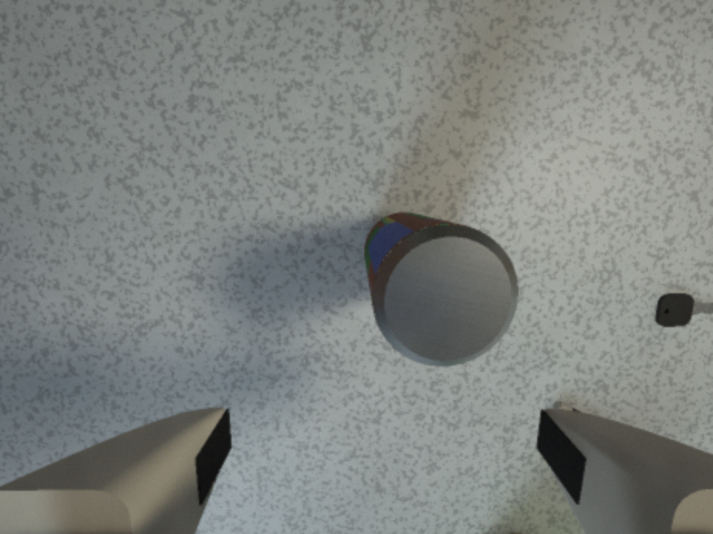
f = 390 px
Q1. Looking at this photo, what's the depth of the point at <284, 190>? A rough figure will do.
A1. 0.26m.

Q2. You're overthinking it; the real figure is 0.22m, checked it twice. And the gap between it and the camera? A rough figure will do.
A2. 0.22m.

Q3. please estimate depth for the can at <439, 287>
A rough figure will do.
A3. 0.11m.

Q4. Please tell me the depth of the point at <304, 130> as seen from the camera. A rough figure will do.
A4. 0.21m.

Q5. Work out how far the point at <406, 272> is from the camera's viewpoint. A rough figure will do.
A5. 0.11m.

